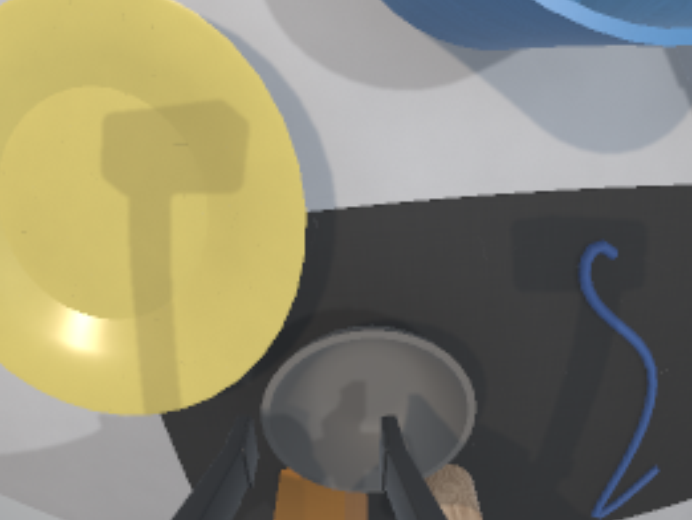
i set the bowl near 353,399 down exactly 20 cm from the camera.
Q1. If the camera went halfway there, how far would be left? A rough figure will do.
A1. Going by the figure you gave, it's 10 cm.

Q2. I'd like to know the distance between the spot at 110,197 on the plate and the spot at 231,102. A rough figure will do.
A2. Taking depth into account, the spot at 110,197 on the plate and the spot at 231,102 are 6 cm apart.

